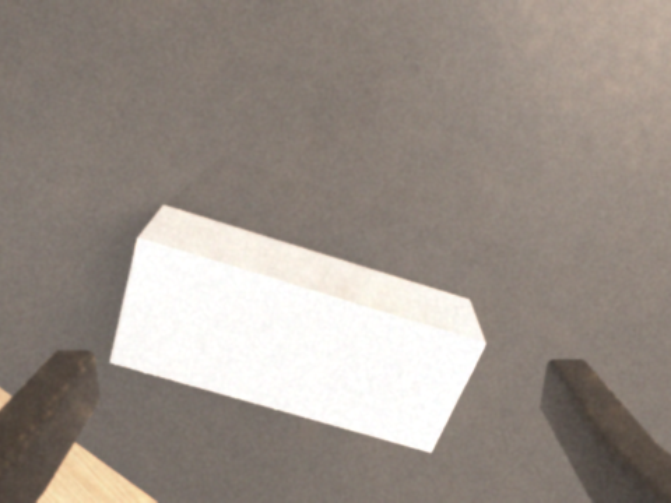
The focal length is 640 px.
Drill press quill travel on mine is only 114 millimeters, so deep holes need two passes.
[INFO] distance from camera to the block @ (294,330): 177 millimeters
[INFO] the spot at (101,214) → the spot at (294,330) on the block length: 70 millimeters
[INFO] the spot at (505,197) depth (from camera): 189 millimeters
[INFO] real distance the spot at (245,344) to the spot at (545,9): 122 millimeters
